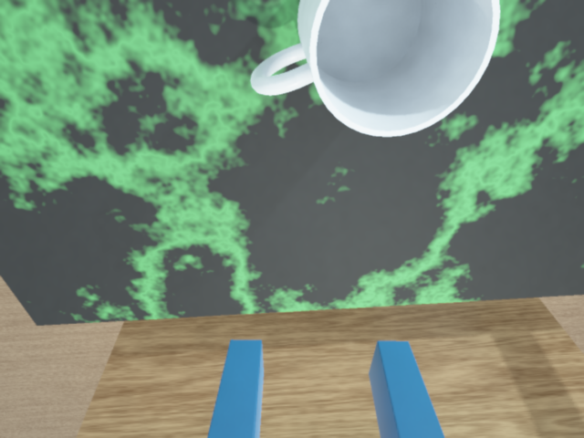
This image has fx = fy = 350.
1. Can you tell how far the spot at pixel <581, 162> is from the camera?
0.33 m
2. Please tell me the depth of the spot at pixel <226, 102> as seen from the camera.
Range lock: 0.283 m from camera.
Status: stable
0.283 m
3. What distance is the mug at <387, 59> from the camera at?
0.266 m
